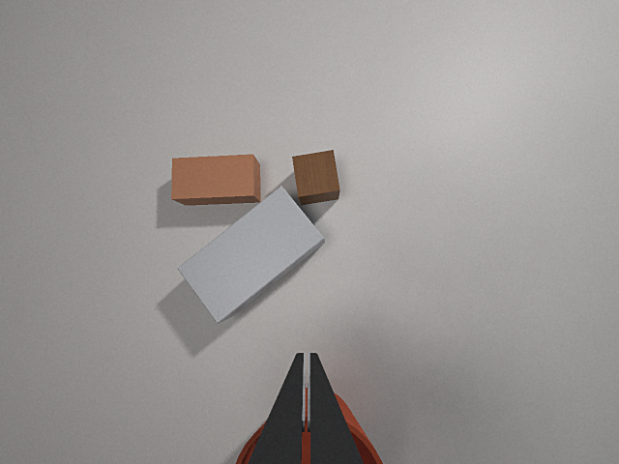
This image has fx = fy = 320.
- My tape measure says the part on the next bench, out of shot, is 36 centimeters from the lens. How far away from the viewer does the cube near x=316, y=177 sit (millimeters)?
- About 250 millimetres.
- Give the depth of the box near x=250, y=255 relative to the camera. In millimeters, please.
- About 242 millimetres.
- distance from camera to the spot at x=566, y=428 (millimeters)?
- About 250 millimetres.
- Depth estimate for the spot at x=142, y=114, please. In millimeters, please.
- About 300 millimetres.
